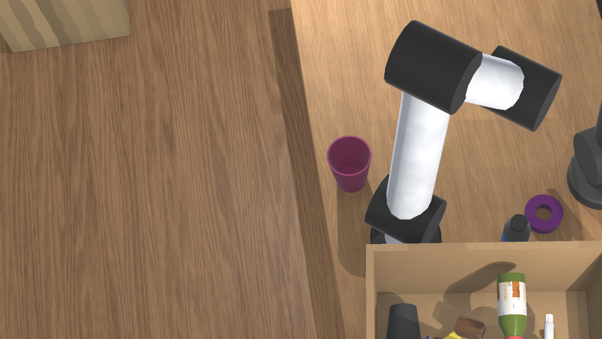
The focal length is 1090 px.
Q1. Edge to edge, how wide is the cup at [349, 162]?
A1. 0.08 m

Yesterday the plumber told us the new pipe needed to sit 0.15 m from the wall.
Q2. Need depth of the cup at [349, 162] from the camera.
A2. 2.03 m

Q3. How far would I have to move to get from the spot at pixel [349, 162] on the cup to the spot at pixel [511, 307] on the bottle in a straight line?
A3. 0.46 m

